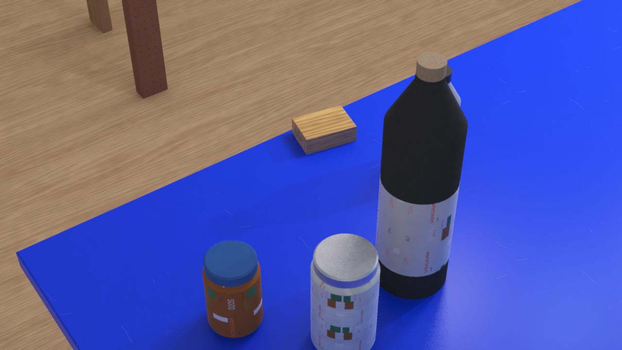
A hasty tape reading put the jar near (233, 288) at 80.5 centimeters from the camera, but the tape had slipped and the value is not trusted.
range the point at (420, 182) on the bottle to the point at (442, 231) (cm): 8.7
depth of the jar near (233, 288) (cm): 98
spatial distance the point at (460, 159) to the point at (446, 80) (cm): 22.2
